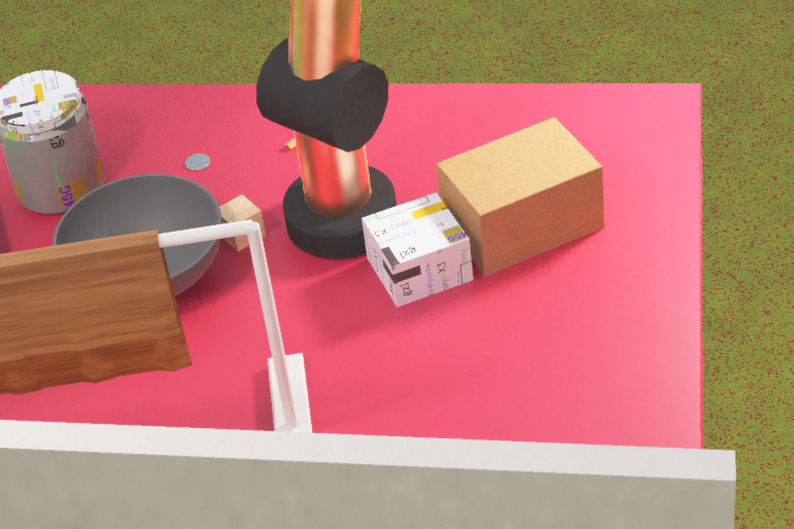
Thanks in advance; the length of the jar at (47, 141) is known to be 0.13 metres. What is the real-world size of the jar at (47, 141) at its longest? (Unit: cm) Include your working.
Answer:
True span ≈ 13.0 cm (as stated)
So the length is 13.0 cm.
